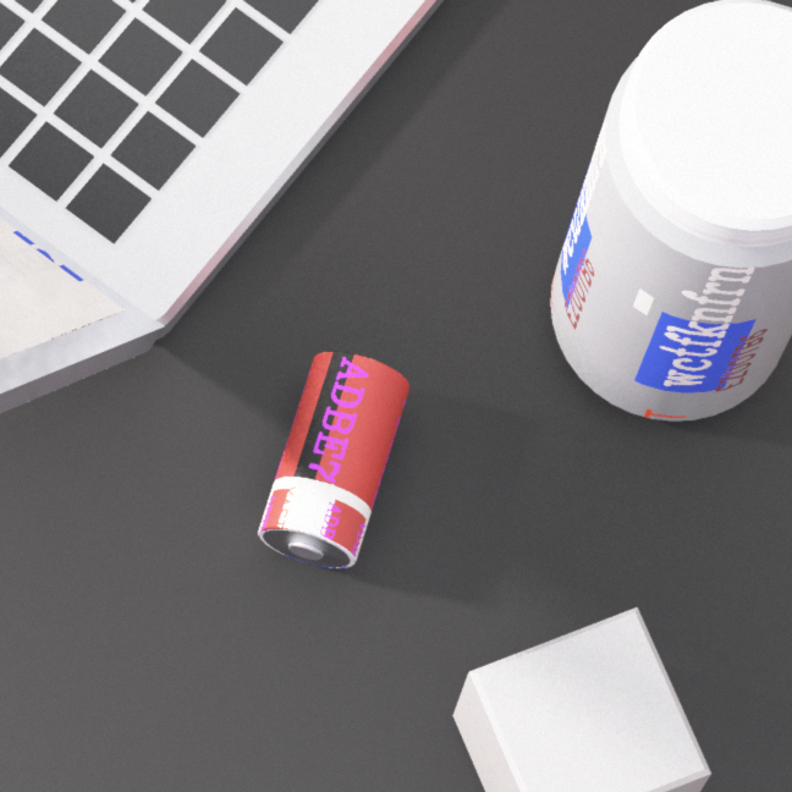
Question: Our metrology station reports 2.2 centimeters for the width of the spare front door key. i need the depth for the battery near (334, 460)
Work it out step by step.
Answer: Actual size: about 2.6 cm
Opposite edges: (286, 444), (381, 474)
Size in pixels = sqrt((381 - 286)^2 + (474 - 444)^2) = 100 px
Focal length: about 4250 px
Depth = focal length * actual size / size in pixels = 4250 * 2.6 / 100 = 110.5 cm
